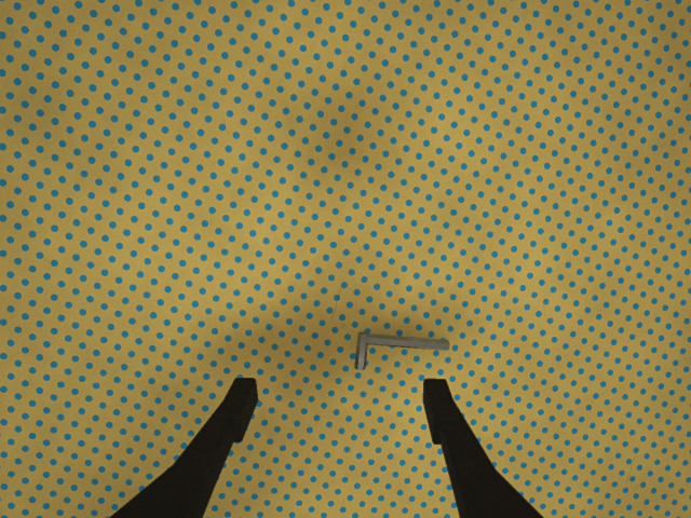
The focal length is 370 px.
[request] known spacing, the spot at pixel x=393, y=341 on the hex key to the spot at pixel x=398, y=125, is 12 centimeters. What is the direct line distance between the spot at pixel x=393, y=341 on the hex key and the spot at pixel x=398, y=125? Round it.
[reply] I'll go with the given 12 centimeters.
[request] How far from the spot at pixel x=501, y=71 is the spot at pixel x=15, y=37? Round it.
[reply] It comes to 26 centimeters.
